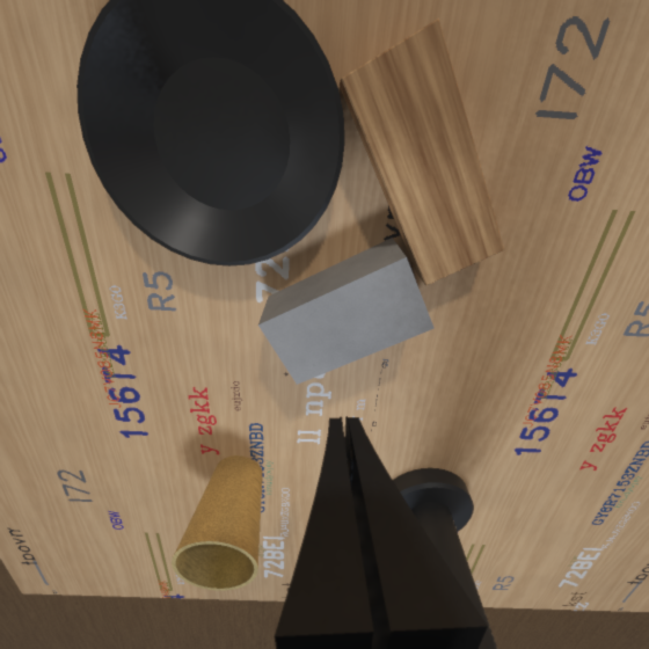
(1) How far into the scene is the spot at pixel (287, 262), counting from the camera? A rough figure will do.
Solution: 25 cm
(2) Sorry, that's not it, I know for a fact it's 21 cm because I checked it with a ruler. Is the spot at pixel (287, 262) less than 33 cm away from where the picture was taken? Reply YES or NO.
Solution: YES
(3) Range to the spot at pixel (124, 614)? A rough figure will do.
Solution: 169 cm
